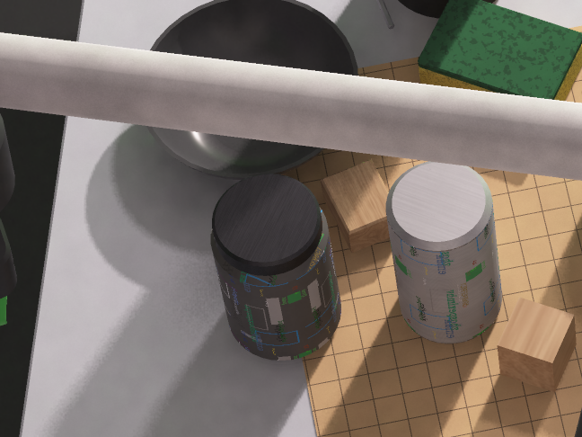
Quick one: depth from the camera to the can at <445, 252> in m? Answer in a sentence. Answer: The camera depth at the can at <445, 252> is 2.35 meters.
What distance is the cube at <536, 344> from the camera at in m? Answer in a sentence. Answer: The camera sees the cube at <536, 344> at a depth of 2.41 meters.
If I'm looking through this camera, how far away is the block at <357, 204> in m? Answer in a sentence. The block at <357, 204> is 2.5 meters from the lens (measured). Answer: The depth of the block at <357, 204> is 2.5 meters.
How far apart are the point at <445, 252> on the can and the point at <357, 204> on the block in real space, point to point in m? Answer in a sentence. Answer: Measured in 3D, the distance from the point at <445, 252> on the can to the point at <357, 204> on the block is 0.15 meters.
